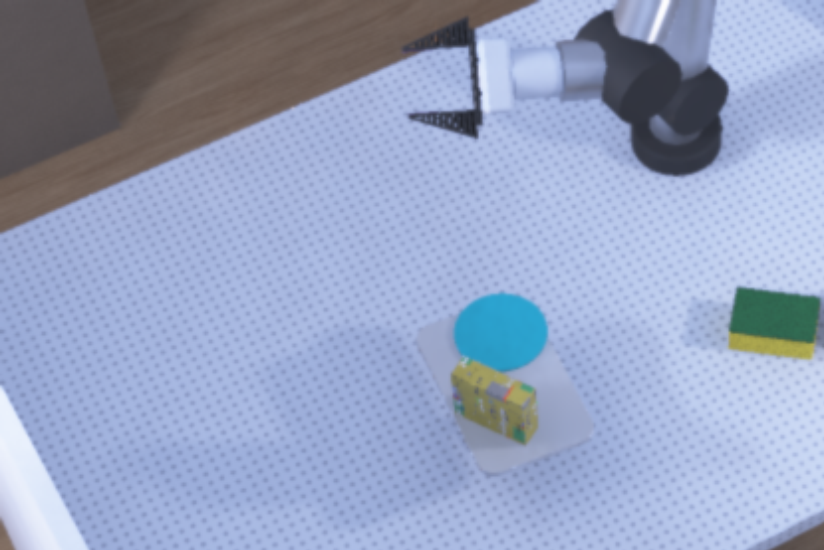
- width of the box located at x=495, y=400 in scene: 0.1 meters.
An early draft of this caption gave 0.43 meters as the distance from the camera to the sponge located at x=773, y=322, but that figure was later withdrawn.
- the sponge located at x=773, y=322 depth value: 2.69 meters.
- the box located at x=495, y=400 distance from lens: 2.5 meters.
